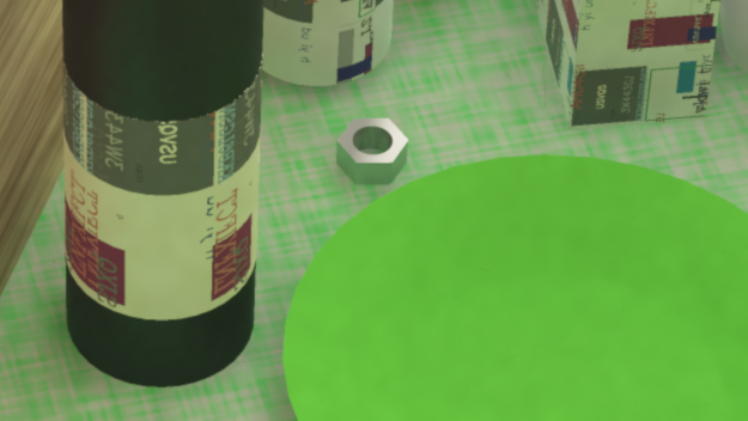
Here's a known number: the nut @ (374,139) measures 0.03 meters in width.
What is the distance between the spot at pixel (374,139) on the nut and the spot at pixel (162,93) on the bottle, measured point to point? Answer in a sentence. It comes to 0.24 meters.
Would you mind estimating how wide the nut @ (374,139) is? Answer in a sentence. I'll go with the given 0.03 meters.
